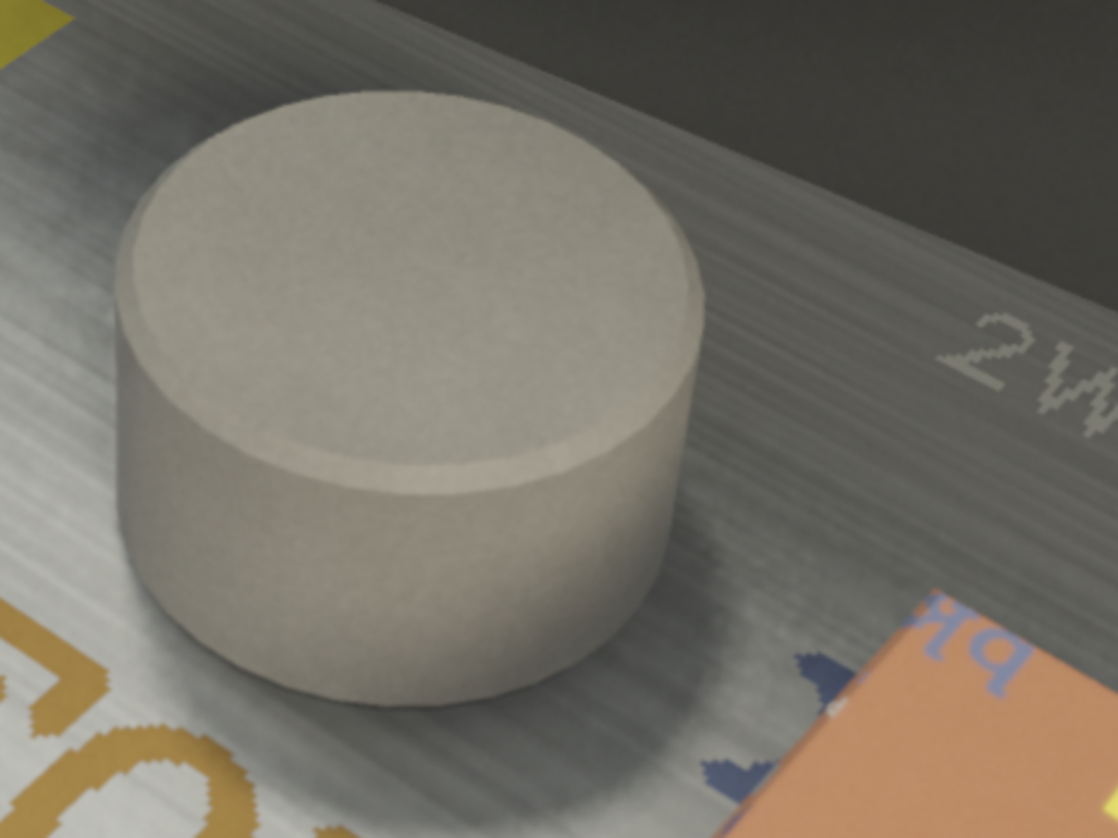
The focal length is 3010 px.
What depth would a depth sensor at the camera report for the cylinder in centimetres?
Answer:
about 20.5 centimeters
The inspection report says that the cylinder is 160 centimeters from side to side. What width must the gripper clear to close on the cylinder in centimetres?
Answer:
About 4 centimeters, going by the photo. Is 160 centimeters a typo?
